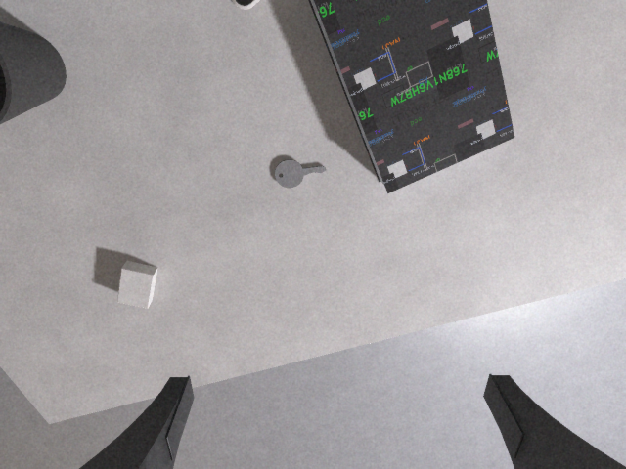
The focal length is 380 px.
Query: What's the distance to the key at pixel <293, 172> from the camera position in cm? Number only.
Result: 35.6
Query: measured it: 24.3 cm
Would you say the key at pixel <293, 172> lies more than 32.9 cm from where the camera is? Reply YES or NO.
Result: NO
